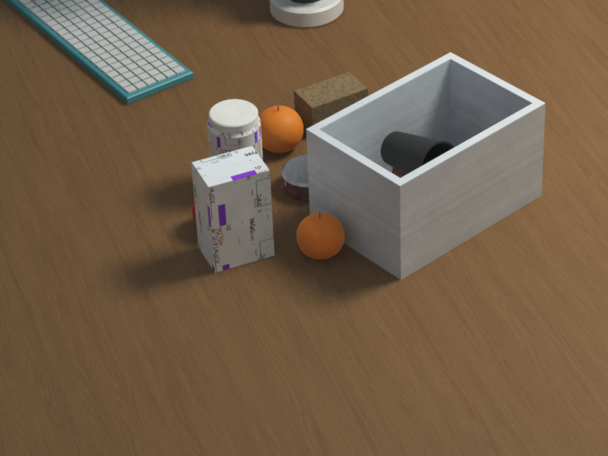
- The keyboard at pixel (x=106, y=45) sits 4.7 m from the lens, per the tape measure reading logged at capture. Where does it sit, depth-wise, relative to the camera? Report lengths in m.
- 4.7 meters
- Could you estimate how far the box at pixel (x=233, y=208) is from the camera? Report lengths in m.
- 3.98 meters
